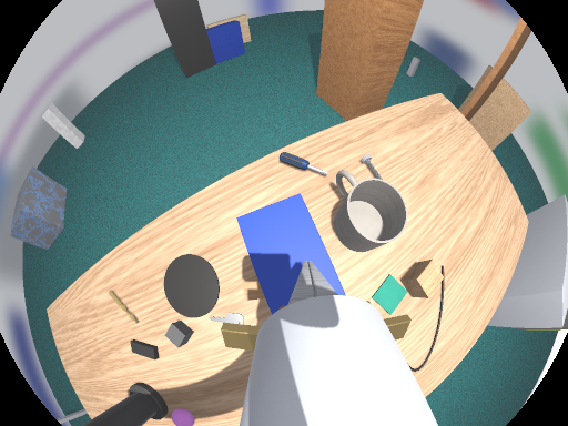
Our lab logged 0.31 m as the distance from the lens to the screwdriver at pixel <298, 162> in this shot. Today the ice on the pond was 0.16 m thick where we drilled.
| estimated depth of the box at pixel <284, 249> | 0.21 m |
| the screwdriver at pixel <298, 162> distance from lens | 0.31 m |
